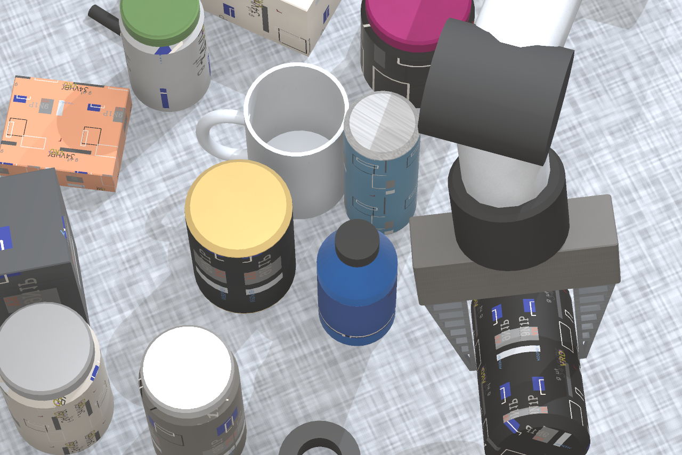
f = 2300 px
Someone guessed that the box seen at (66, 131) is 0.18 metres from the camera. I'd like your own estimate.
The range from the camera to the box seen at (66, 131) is 1.69 metres.
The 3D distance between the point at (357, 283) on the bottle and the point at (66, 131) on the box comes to 0.27 metres.
